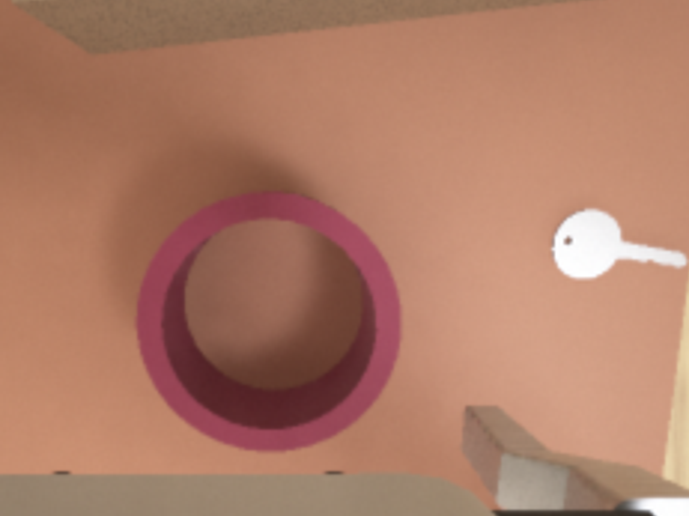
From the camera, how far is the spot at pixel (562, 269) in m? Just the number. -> 0.274
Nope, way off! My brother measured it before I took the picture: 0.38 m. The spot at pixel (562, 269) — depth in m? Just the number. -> 0.38
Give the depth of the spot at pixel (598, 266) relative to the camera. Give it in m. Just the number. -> 0.379
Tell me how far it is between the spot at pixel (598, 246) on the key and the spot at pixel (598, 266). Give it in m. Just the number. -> 0.012
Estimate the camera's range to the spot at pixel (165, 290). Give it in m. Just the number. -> 0.298
